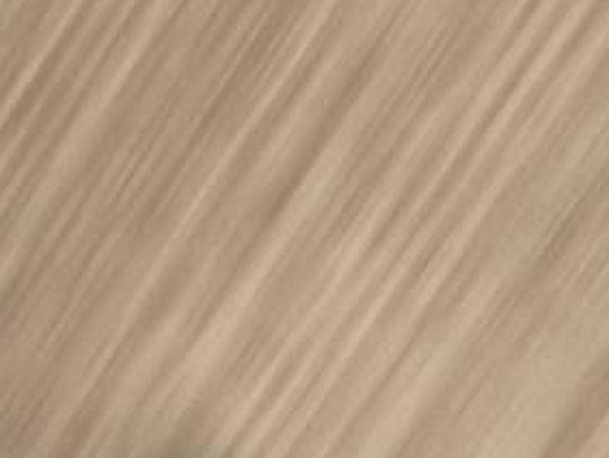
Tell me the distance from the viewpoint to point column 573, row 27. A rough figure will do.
0.17 m.
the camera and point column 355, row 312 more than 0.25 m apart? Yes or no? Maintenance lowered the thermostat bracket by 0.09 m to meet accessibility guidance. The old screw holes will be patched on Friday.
No.
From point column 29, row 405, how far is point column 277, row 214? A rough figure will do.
0.06 m.
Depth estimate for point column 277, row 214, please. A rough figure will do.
0.17 m.
